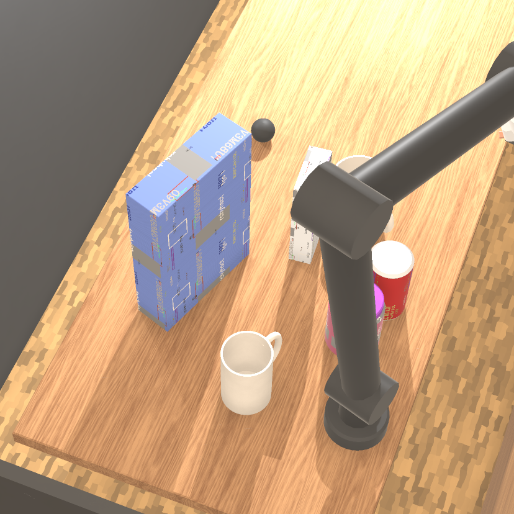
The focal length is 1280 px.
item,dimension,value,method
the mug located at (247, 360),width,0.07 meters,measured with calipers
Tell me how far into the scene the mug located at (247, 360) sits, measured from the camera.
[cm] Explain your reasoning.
Actual size ≈ 7.0 cm (as stated)
Edges: (221, 371), (272, 374)
Size in the image = √((272 - 221)² + (374 - 371)²) = 51 px
Distance from the camera = focal length × actual size / size in the image = 1280 × 7.0 / 51 = 175.7 cm
